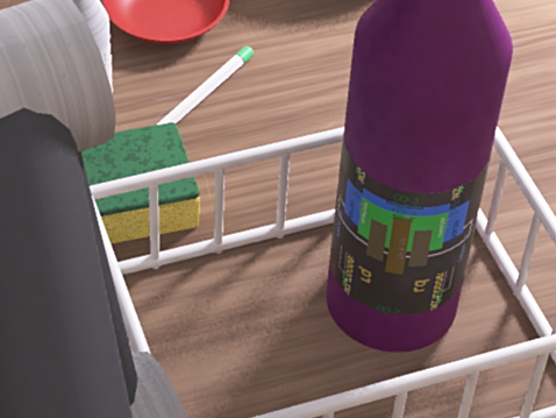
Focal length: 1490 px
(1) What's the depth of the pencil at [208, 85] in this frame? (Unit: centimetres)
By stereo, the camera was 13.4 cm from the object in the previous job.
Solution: 111.9
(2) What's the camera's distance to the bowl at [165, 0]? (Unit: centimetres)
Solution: 118.9
